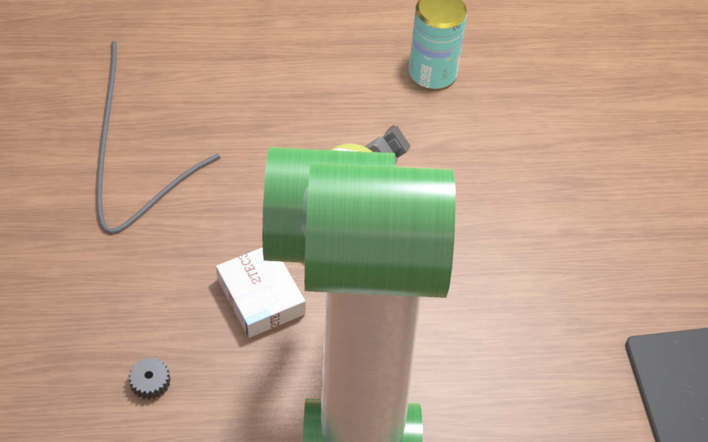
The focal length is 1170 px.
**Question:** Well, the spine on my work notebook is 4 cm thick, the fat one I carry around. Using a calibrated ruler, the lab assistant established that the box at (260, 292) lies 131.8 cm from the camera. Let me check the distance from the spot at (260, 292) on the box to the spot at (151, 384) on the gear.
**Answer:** 15.8 cm.

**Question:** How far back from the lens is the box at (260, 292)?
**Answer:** 131.8 cm.

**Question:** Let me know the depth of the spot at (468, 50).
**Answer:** 159.2 cm.

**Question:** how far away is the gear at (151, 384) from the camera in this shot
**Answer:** 126 cm.

